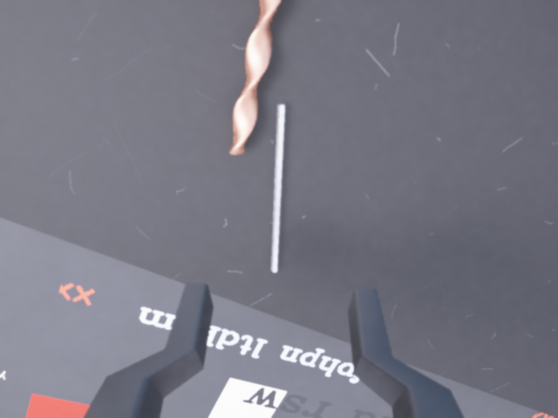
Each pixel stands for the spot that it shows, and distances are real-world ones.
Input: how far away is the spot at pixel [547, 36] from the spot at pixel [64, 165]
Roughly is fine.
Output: ~19 centimetres
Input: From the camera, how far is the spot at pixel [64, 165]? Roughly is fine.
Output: ~15 centimetres
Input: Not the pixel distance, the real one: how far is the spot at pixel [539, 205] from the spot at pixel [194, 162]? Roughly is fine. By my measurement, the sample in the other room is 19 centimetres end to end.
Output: ~16 centimetres
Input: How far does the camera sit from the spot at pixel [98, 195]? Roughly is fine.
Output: ~16 centimetres
